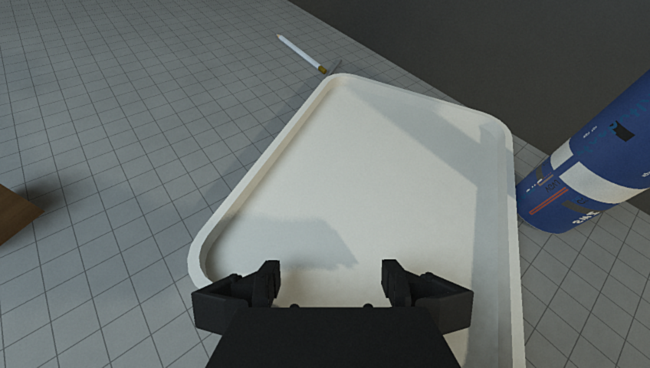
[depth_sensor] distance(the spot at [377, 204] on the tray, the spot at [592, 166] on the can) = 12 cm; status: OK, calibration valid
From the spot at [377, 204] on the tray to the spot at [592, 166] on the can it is 12 cm.
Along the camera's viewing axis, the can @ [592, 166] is 14 cm out.
